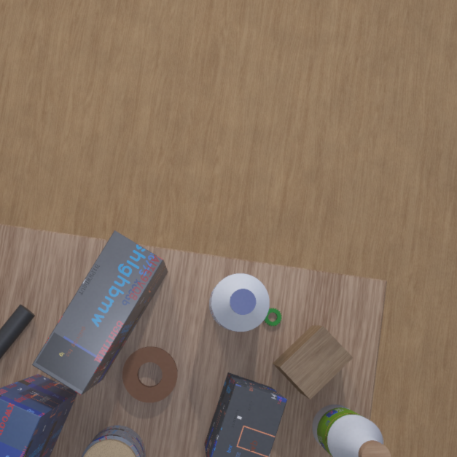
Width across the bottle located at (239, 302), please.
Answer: roughly 71 millimeters
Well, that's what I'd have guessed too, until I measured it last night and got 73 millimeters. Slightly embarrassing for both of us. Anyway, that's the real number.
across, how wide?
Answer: 73 millimeters
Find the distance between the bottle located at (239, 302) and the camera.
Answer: roughly 955 millimeters
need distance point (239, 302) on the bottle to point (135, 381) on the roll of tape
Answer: roughly 210 millimeters
